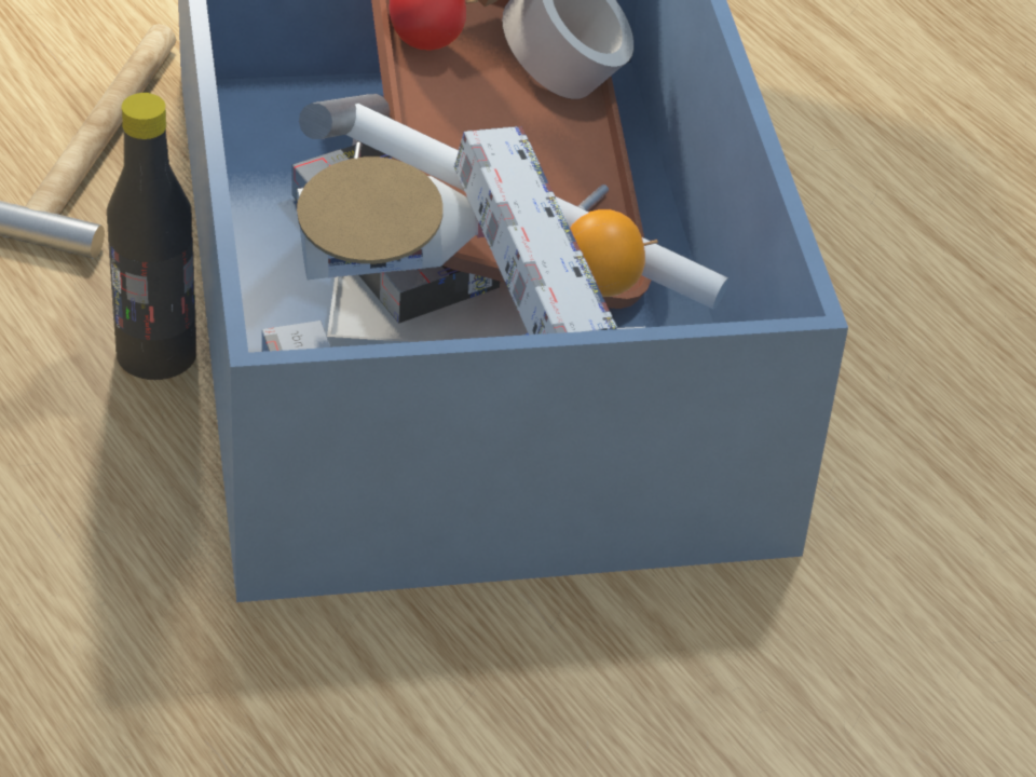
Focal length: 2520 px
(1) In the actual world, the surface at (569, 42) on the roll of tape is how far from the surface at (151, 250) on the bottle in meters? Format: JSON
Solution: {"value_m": 0.41}
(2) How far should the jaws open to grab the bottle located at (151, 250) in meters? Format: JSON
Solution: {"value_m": 0.06}
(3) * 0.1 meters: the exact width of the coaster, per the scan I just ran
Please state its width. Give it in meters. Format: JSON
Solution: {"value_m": 0.1}
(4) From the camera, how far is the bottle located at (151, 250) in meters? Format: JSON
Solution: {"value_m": 1.76}
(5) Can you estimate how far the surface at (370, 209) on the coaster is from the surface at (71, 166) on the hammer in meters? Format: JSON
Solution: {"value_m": 0.33}
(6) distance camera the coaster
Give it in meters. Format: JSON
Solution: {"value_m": 1.76}
